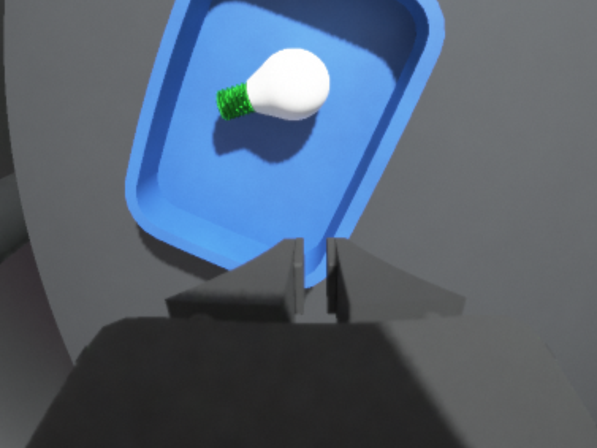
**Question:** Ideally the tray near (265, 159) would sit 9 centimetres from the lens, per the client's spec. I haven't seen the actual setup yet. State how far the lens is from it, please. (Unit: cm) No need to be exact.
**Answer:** In camera coordinates, the tray near (265, 159) has a depth of 17 centimetres.

